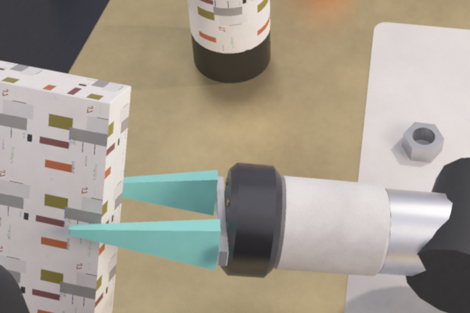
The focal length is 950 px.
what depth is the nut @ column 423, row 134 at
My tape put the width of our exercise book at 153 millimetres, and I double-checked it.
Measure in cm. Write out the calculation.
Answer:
Actual size ≈ 3.6 cm
Endpoints: (402, 140), (443, 144)
Size in pixels = √((443 - 402)² + (144 - 140)²) = 41 px
Distance from the camera = focal length × actual size / size in pixels = 950 × 3.6 / 41 = 83.4 cm
